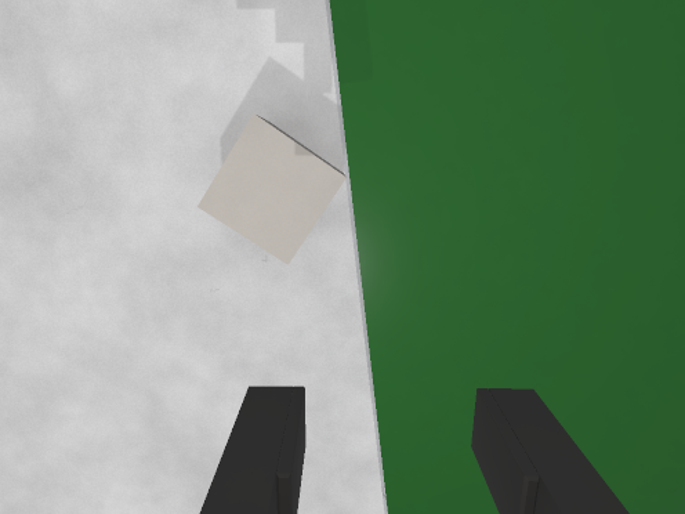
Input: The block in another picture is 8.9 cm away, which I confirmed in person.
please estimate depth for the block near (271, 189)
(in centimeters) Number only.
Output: 17
